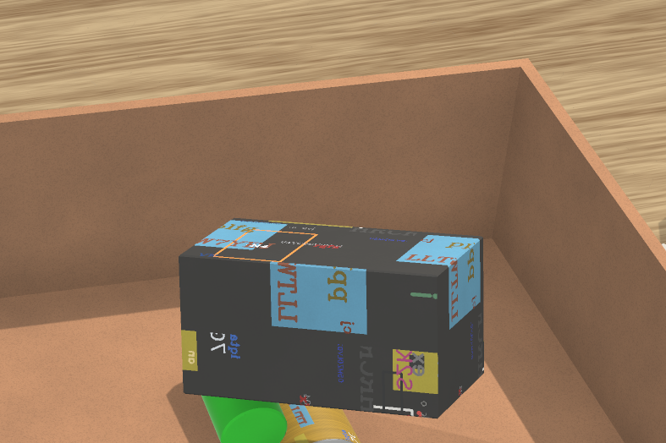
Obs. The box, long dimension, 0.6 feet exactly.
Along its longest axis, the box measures 0.6 feet.
